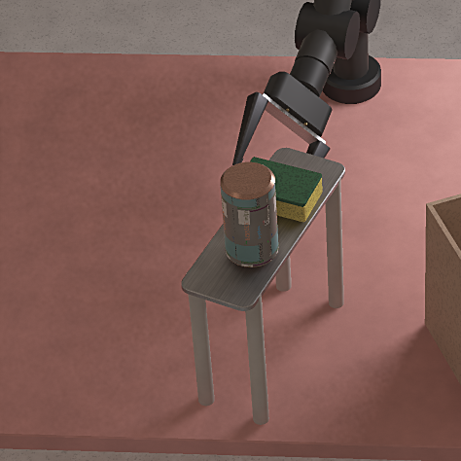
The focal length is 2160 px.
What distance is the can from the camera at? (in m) 2.59 meters
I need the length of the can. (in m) 0.13 meters
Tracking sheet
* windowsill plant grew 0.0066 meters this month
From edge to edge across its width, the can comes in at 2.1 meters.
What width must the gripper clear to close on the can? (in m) Roughly 0.06 meters. The 2.1 meters figure must have the wrong number or unit.
